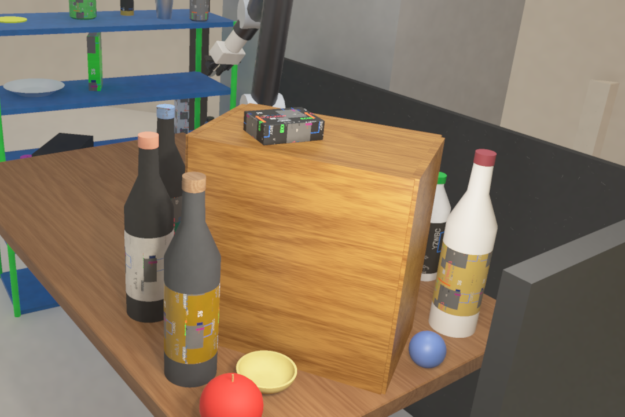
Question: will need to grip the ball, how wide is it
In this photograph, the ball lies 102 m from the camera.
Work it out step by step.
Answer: 102 m can't be right, so I'll go by the picture.
Distance from the camera ~ 101.7 cm
Endpoints: (408, 349), (445, 349)
Span in the image = 445 - 408 = 37 px
Focal length ~ 700 px
Physical span = distance from the camera * span in the image / focal length = 101.7 * 37 / 700 = 5.4 cm
